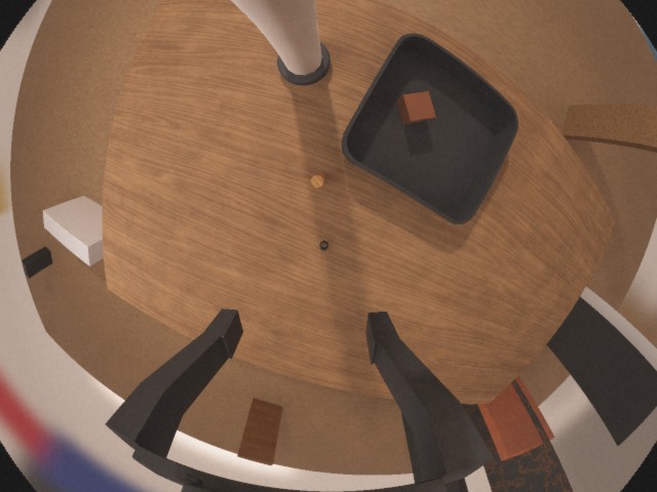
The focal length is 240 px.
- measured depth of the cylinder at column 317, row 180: 35 centimeters
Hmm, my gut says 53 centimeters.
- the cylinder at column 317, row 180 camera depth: 35 centimeters
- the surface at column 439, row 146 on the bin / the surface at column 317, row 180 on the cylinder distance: 23 centimeters
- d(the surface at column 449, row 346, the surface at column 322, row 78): 70 centimeters
